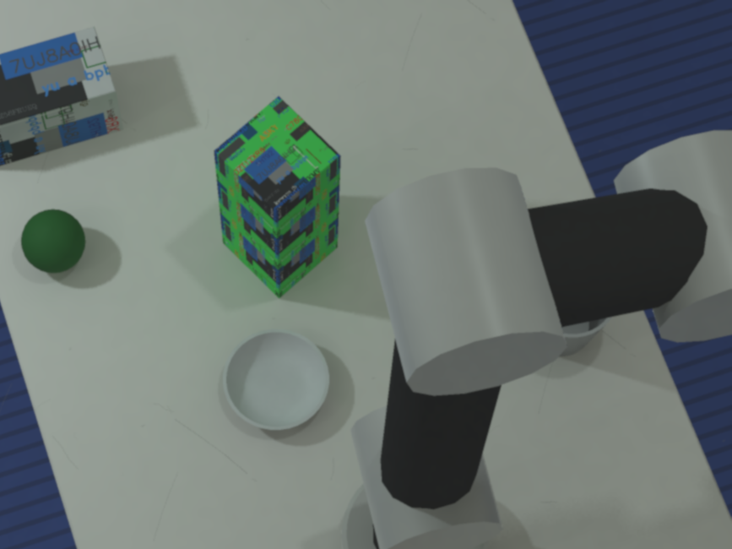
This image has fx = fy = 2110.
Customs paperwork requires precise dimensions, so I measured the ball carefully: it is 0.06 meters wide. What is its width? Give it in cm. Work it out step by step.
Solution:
Actual size ≈ 6.0 cm (given)
There's nothing to calculate: the width is 6.0 cm.
